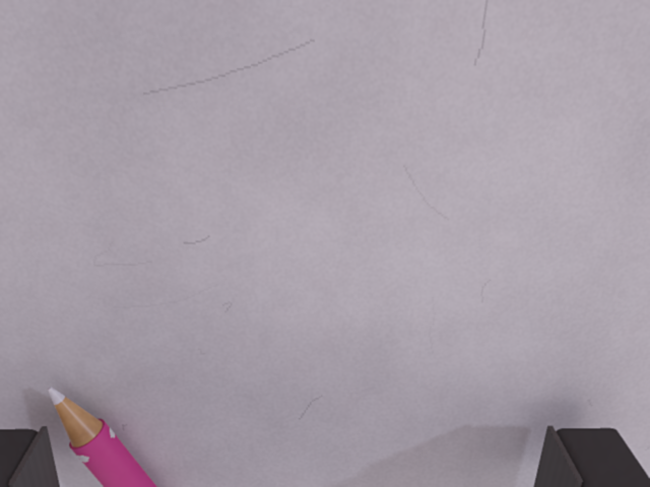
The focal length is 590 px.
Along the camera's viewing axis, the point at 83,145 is 99mm out.
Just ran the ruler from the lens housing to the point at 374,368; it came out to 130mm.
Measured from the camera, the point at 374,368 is 130mm away.
